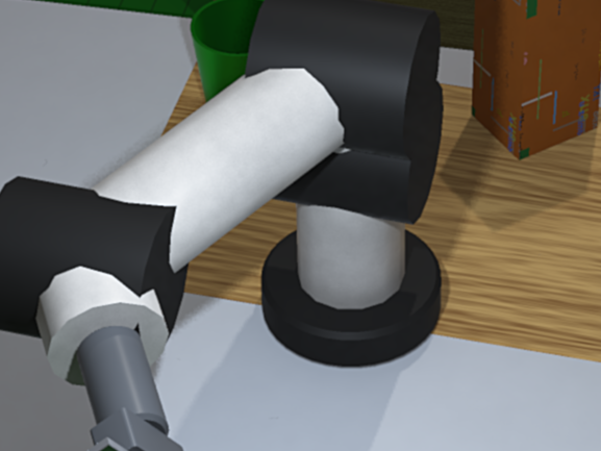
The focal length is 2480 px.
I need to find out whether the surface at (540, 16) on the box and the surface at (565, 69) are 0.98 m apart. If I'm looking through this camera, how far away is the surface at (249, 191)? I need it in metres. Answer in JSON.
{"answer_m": 1.63}
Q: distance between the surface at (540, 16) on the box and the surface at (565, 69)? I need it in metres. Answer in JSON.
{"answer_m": 0.07}
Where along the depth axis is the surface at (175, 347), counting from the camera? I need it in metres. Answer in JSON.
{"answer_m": 1.83}
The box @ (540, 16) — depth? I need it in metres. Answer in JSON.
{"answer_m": 1.89}
